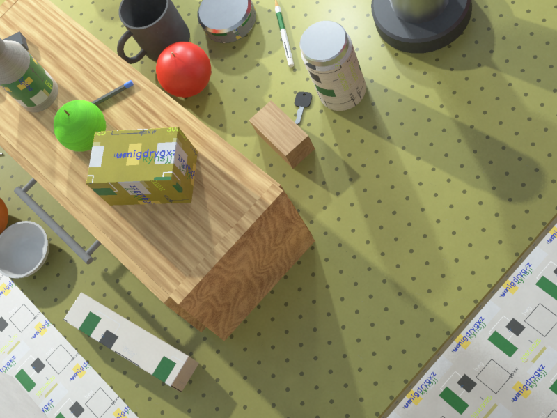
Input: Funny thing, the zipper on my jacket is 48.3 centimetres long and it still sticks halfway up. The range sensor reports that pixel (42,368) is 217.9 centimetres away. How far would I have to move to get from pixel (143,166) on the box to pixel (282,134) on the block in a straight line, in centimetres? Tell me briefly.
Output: It comes to 25.7 centimetres.
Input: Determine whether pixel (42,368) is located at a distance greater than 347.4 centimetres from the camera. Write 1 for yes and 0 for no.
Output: 0
